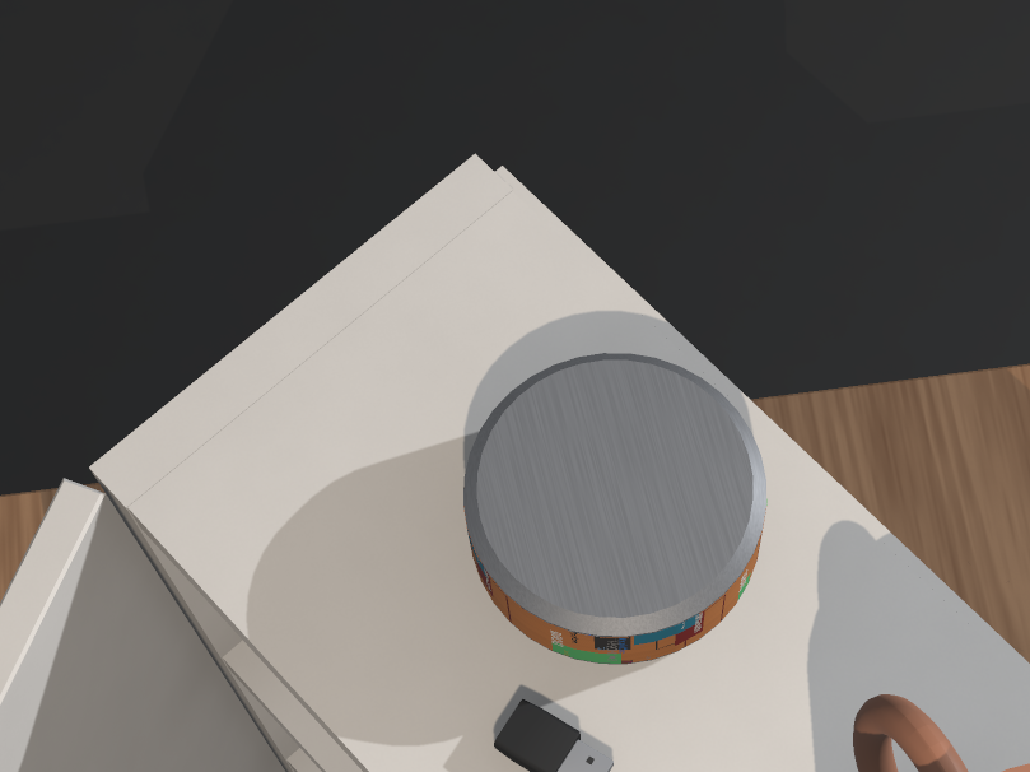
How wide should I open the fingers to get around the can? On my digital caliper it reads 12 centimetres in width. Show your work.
Physical size: about 12.0 cm, as given
Answer: 12.0 cm
